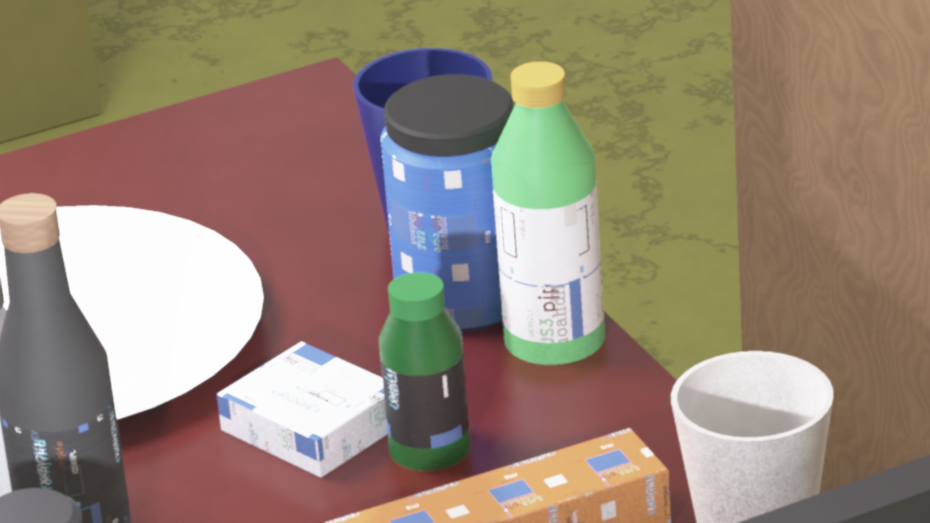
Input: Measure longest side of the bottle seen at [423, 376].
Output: It measures roughly 0.11 m.
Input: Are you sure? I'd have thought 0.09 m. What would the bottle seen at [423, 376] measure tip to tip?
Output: It's 0.11 m long.
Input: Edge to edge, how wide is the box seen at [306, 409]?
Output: About 0.09 m across.
